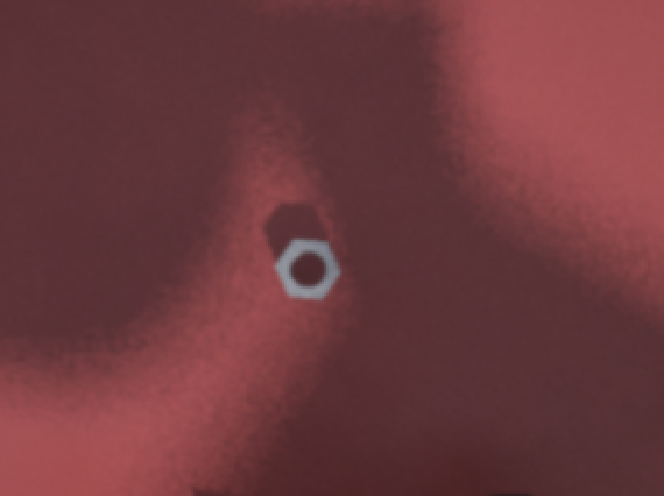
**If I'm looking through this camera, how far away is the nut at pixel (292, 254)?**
144 mm

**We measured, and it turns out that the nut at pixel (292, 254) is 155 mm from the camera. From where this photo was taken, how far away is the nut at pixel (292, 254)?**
155 mm

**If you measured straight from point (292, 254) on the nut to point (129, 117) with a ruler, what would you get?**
41 mm

